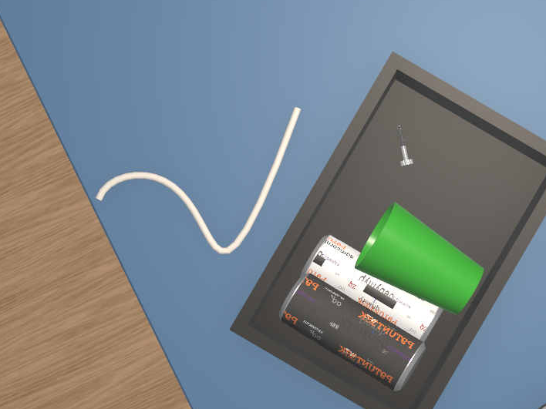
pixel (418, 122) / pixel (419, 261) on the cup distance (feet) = 0.6
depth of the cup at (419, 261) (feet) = 6.5
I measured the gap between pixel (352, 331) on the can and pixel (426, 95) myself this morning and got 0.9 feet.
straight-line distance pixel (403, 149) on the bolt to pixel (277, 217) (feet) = 0.5
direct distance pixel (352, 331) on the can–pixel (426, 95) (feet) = 0.9
